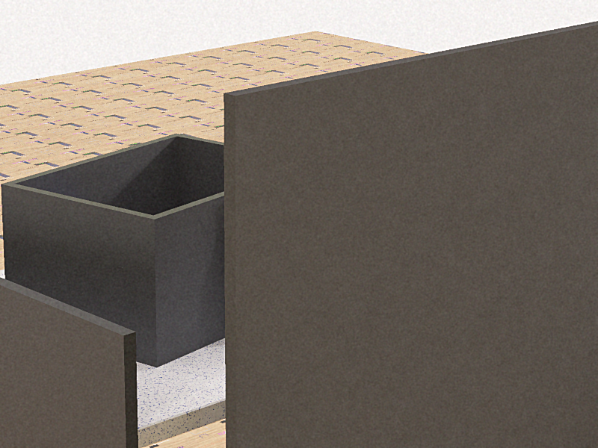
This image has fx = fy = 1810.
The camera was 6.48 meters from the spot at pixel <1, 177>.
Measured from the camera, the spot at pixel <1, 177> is 6.48 meters away.
